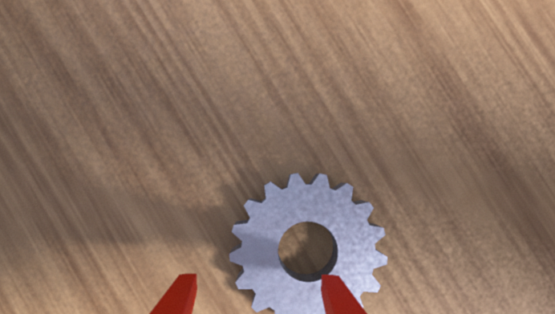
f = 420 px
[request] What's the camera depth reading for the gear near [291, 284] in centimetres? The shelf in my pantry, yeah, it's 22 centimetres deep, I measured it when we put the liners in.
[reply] The range from the camera to the gear near [291, 284] is 12 centimetres.
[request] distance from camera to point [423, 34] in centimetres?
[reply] Point [423, 34] is at a depth of 13 centimetres.
